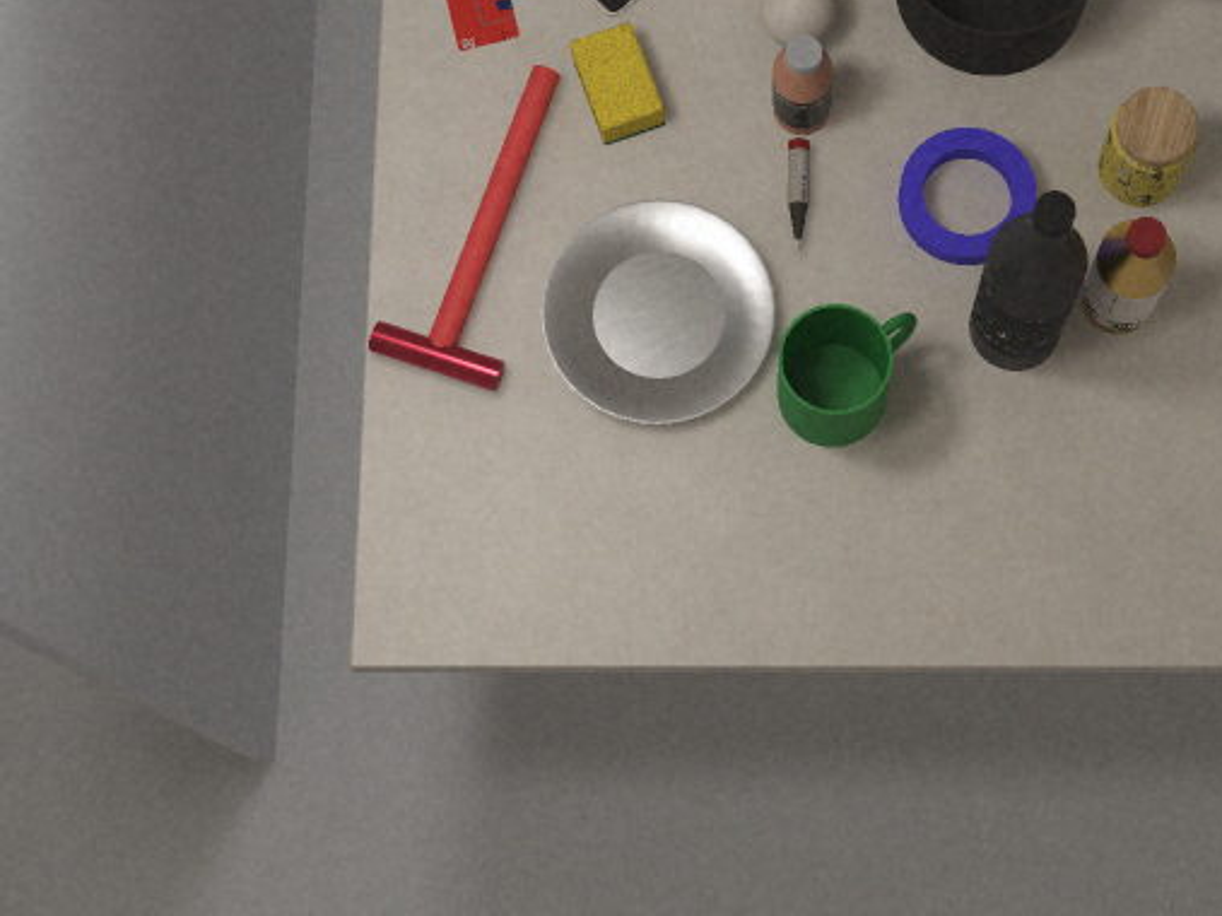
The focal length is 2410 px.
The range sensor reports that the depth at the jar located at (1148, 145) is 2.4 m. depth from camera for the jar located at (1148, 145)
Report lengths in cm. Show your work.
Distance from the camera = 240.0 cm (from the question)
No estimate is needed, so the answer is 240.0 cm.
